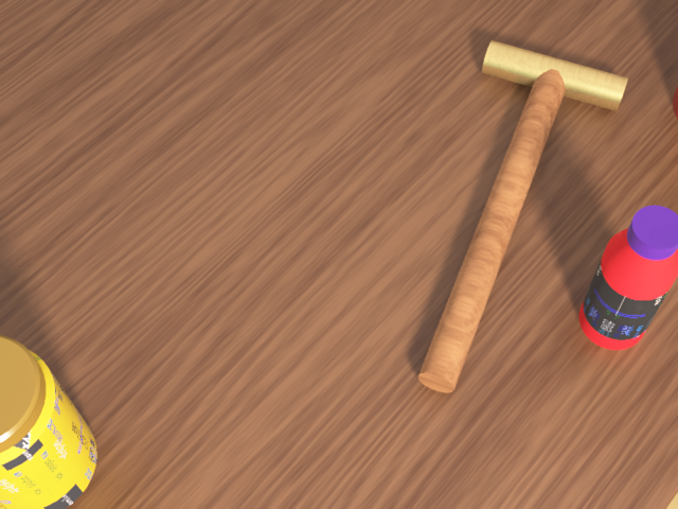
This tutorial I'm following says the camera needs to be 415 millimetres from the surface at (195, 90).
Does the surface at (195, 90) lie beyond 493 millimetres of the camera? Yes.
